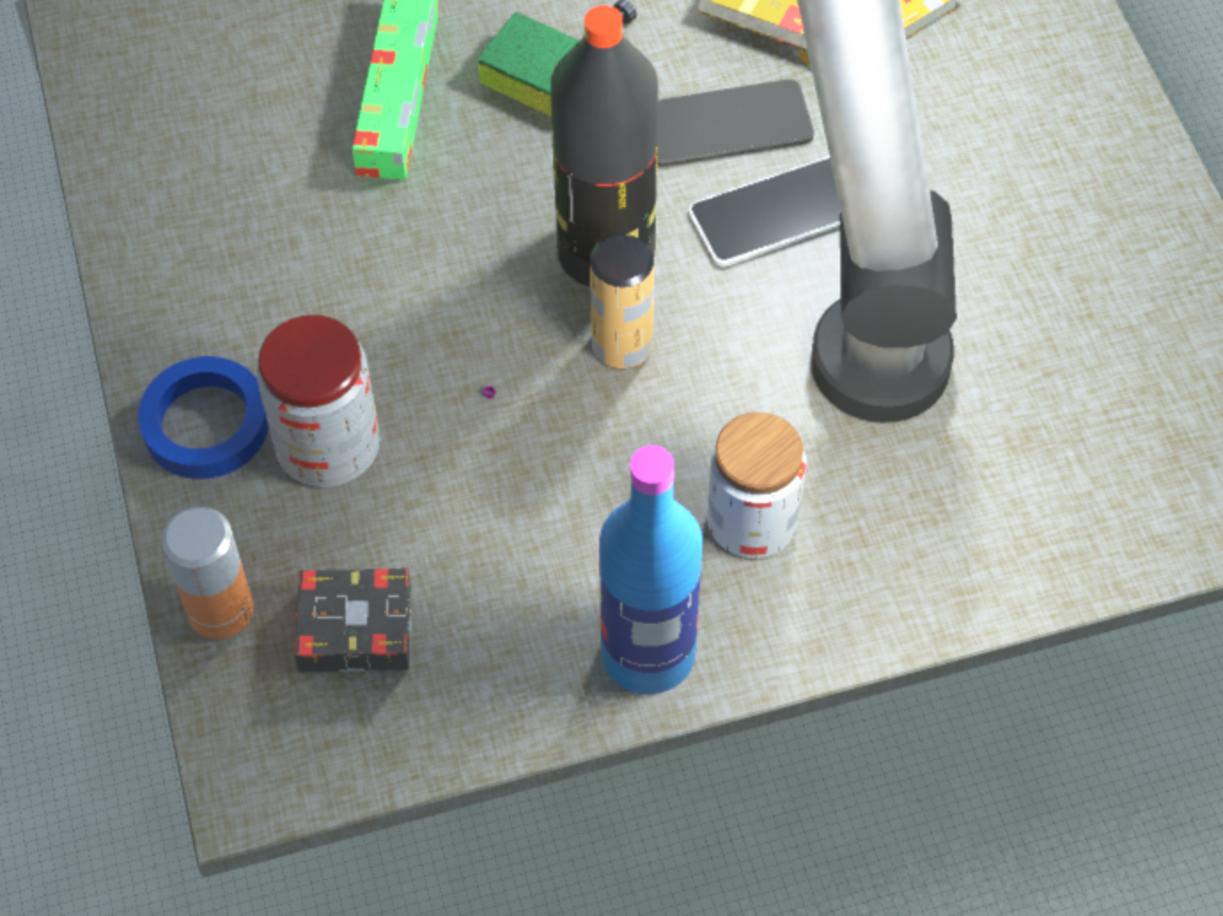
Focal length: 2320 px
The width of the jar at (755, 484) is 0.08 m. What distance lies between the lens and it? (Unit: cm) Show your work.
Physical size ≈ 8.0 cm (from the question)
Edge pixels: (709, 481), (801, 488)
Apparent size = √((801 - 709)² + (488 - 481)²) = 92 px
Depth = focal length × physical size / apparent size = 2320 × 8.0 / 92 = 201.7 cm
